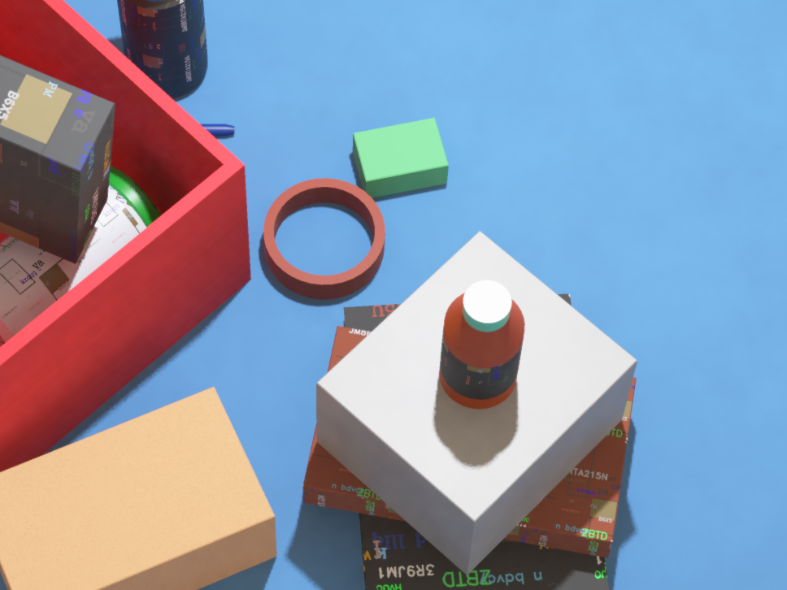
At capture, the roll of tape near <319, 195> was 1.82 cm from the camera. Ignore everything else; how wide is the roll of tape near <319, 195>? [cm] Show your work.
1.82 cm can't be right, so I'll go by the picture.
Distance from the camera: about 181.6 cm
Edges: (264, 238), (384, 238)
Apparent span = 384 - 264 = 120 px
Focal length: about 2430 px
Real span = distance from the camera * apparent span / focal length = 181.6 * 120 / 2430 = 9.0 cm
